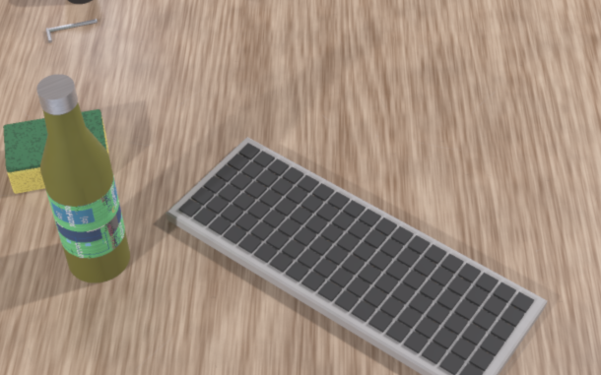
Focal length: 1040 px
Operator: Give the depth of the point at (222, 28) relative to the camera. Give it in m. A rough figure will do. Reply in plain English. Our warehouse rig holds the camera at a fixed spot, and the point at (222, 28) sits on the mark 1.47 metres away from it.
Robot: 1.47 metres.
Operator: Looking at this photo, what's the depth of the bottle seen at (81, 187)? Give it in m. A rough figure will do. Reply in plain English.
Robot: 1.06 metres from the camera.
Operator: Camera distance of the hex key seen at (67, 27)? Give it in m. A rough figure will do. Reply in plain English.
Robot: That's 1.47 metres.
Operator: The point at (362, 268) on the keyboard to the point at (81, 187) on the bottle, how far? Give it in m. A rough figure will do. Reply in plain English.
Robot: 0.33 metres
